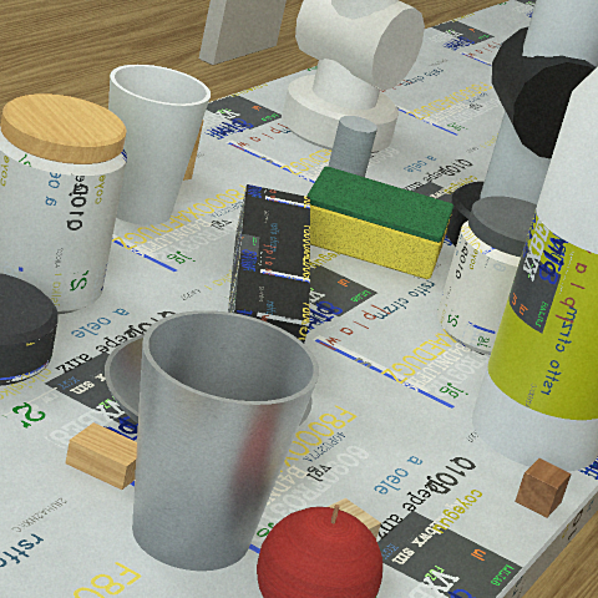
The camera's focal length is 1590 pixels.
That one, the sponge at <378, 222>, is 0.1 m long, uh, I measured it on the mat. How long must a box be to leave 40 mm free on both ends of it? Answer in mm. 180 mm.
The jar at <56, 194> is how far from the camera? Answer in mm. ~947 mm.
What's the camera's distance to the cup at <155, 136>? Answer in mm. ~1095 mm.
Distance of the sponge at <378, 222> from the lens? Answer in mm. ~1165 mm.
